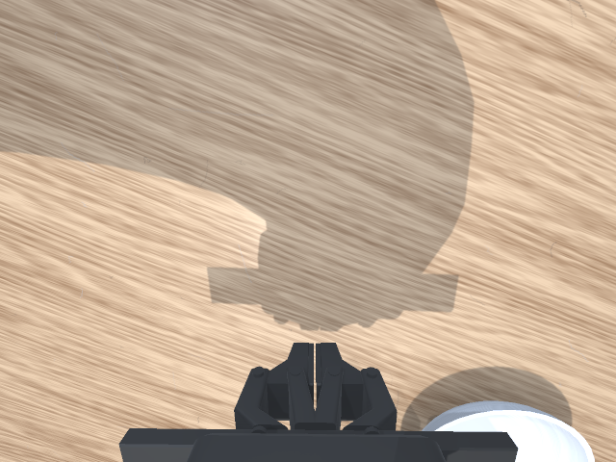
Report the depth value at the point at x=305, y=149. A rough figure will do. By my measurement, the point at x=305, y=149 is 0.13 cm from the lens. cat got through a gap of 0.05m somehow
Roughly 0.13m. The 0.13 cm figure must have the wrong number or unit.
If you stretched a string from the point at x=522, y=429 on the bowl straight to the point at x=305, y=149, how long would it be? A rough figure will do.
0.21m
